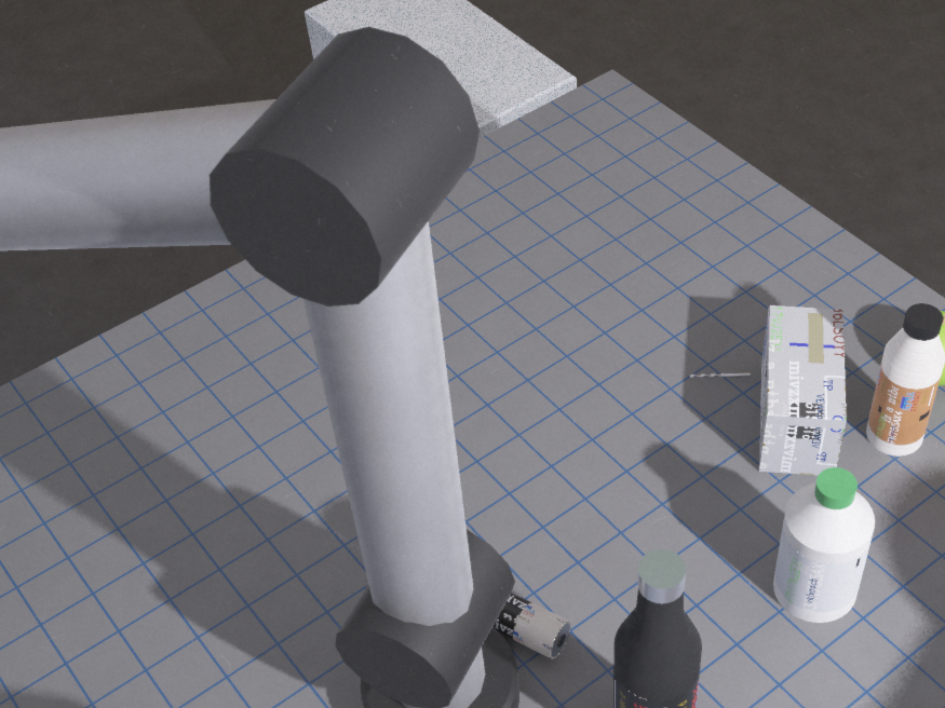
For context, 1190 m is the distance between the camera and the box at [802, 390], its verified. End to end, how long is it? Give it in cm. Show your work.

1190 m can't be right, so I'll go by the picture.
Distance ≈ 119.0 cm
Edges: (801, 473), (806, 307)
Size in the image = √((806 - 801)² + (473 - 307)²) = 166 px
Focal length ≈ 1350 px
Actual size = distance · size in the image / focal length = 119.0 · 166 / 1350 = 14.6 cm
